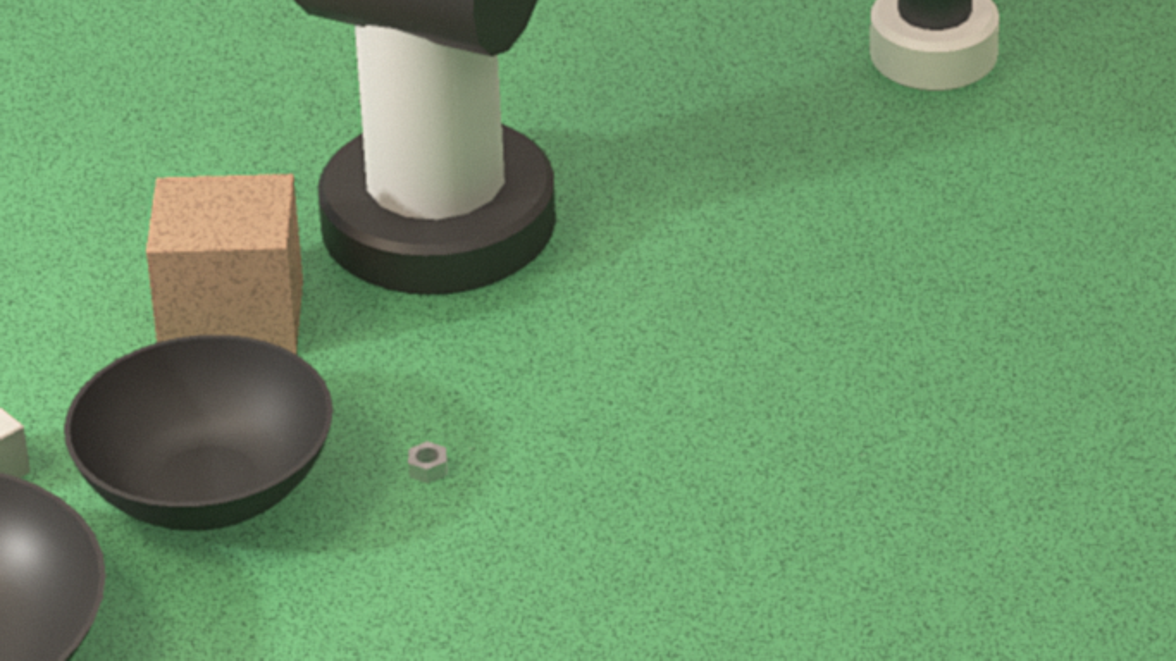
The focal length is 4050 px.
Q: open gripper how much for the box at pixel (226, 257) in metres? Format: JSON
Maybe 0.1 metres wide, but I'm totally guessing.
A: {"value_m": 0.08}
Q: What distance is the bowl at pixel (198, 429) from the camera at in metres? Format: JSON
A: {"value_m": 2.13}
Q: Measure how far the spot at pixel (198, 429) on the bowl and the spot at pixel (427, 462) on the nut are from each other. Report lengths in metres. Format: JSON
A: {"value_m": 0.12}
